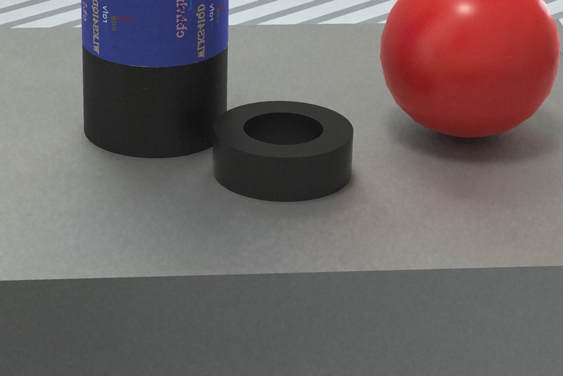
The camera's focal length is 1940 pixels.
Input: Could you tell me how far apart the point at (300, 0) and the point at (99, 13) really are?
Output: around 1757 millimeters
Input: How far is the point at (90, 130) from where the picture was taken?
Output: around 803 millimeters
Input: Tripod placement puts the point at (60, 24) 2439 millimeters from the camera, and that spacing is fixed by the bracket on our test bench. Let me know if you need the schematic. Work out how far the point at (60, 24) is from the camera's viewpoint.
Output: 2439 millimeters
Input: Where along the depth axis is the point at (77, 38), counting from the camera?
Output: around 919 millimeters
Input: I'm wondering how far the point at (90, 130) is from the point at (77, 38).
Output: around 120 millimeters
